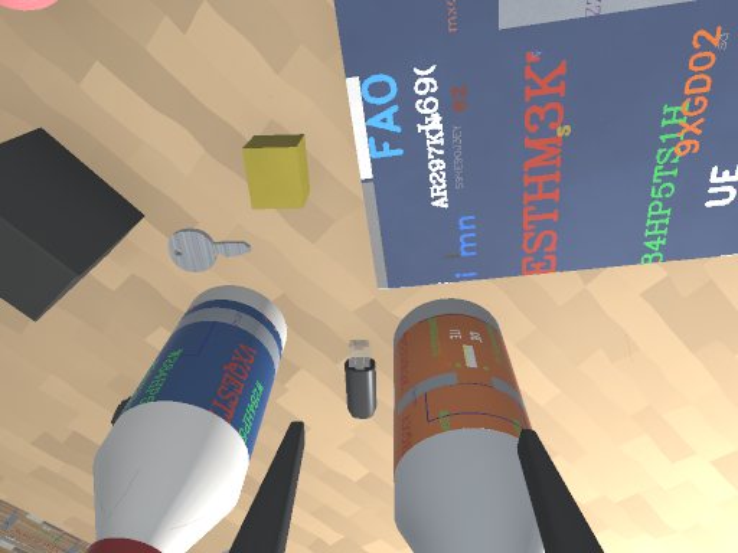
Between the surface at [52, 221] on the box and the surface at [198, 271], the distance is 7.6 centimeters.
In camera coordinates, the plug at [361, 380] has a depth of 29.3 centimeters.
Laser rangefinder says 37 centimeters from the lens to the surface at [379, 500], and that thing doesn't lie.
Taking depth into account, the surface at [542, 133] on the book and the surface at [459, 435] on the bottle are 13.5 centimeters apart.
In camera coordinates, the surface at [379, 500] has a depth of 37 centimeters.
